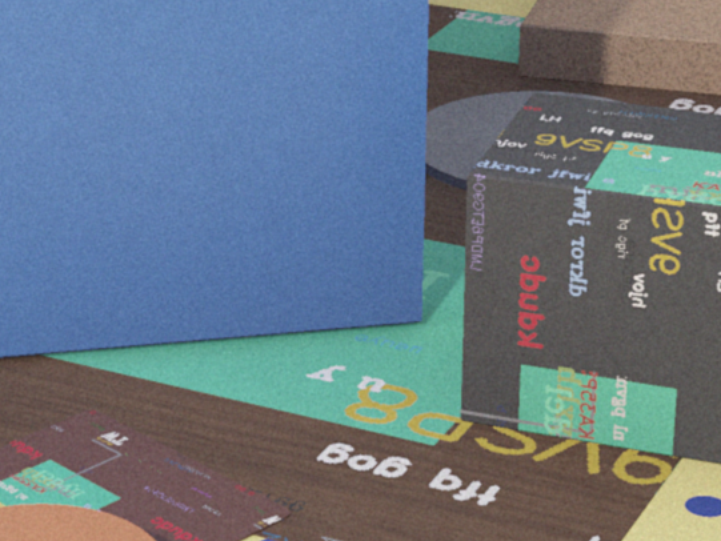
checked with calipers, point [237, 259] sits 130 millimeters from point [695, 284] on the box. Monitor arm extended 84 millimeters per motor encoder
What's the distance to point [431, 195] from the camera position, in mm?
768 millimeters.
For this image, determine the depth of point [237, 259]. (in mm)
661 millimeters.
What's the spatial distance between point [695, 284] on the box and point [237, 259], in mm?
130 millimeters.
